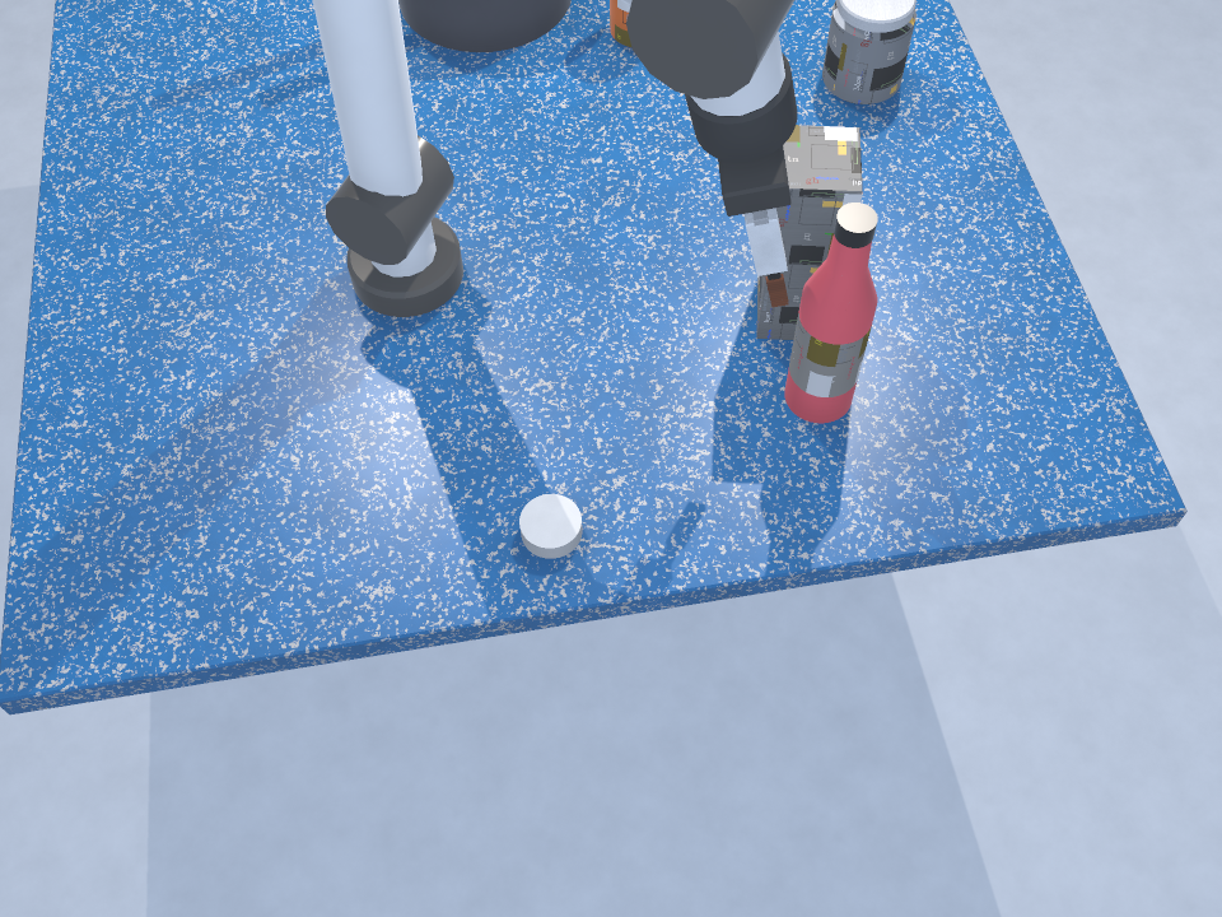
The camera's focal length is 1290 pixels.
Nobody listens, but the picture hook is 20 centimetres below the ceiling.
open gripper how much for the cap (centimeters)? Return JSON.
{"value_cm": 5}
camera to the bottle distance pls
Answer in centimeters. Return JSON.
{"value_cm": 101.5}
